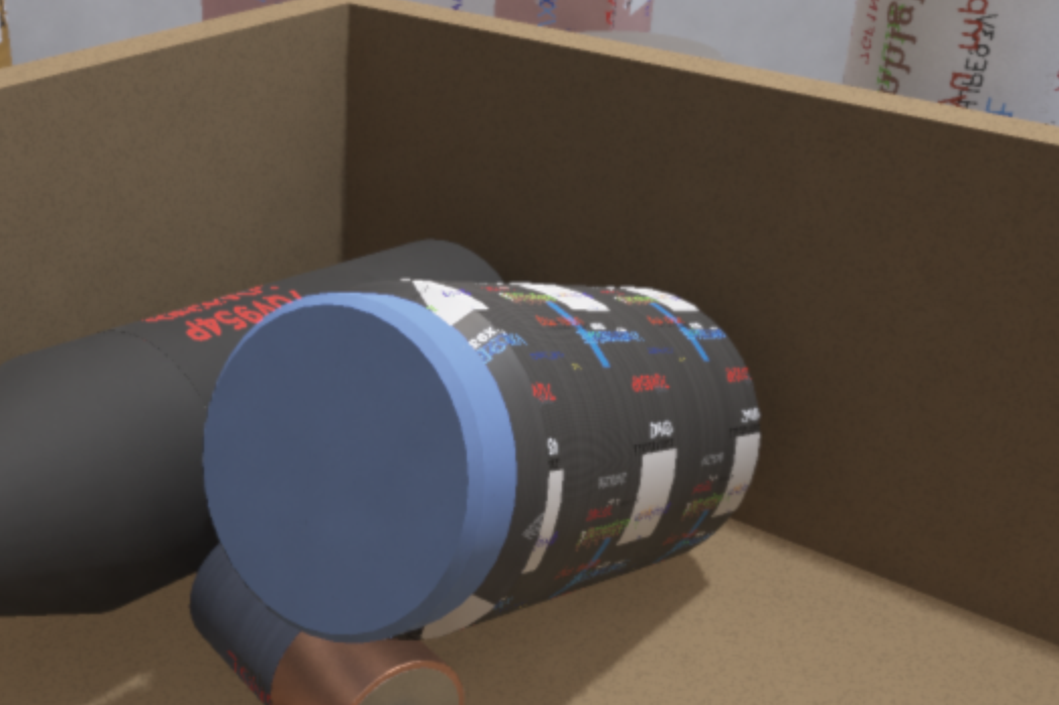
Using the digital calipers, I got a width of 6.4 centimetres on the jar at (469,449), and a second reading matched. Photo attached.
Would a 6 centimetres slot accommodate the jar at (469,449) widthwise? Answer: No
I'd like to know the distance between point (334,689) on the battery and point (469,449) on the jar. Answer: The segment joining point (334,689) on the battery and point (469,449) on the jar has a length of 6.5 centimetres.
